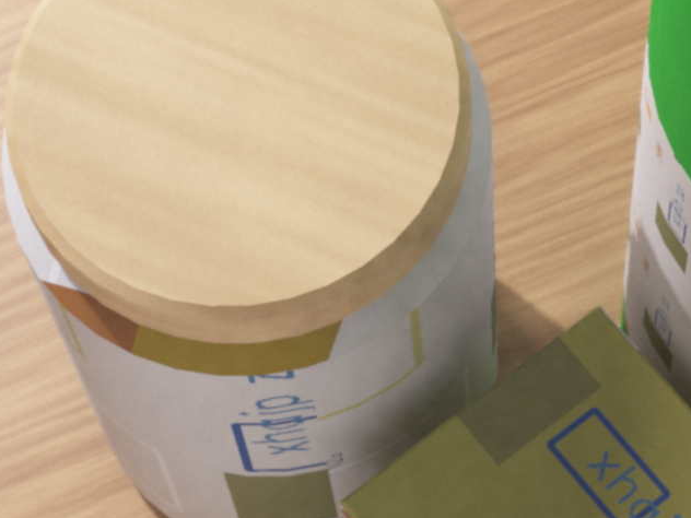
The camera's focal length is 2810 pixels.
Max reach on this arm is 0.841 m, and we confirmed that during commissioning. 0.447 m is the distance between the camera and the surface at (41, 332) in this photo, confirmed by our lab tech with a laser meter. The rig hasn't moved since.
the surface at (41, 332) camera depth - 0.447 m
